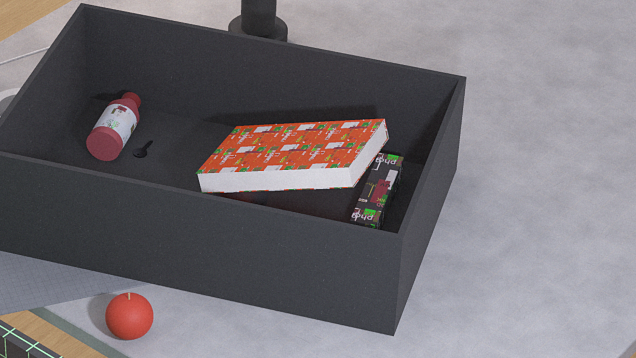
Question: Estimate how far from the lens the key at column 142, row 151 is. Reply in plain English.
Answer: The key at column 142, row 151 sits about 3.09 meters away.

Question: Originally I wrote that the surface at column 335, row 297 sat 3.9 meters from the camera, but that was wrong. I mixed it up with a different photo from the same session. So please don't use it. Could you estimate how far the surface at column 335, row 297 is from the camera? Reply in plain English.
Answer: The camera is 2.78 meters from the surface at column 335, row 297.

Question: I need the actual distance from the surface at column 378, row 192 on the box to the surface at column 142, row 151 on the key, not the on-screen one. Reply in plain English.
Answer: About 0.38 meters, straight-line.

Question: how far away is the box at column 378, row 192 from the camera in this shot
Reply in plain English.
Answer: It's 2.97 meters away.

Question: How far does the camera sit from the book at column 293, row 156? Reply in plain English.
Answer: 2.87 meters.

